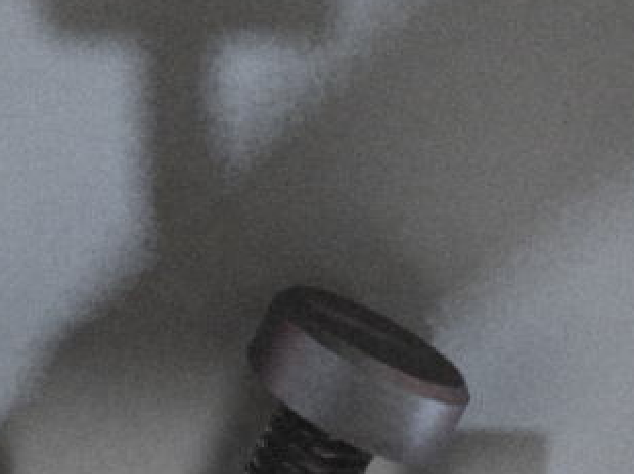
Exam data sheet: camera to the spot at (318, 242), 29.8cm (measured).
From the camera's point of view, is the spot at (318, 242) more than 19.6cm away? Yes.
